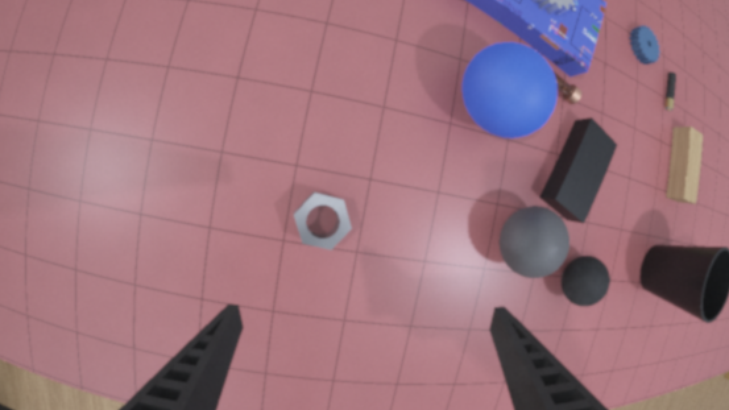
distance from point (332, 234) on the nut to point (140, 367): 0.178 metres.
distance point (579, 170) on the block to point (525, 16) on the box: 0.125 metres.
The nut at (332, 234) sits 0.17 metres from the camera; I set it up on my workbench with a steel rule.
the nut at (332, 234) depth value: 0.17 metres.
